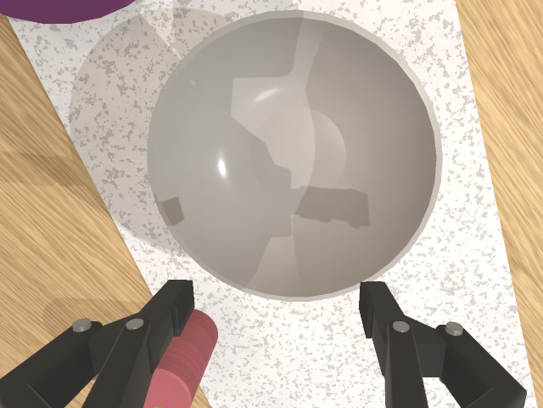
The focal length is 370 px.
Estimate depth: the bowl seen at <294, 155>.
9 in.
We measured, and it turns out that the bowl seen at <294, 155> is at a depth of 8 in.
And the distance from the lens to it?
8 in.
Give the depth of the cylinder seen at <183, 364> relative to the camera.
8 in.
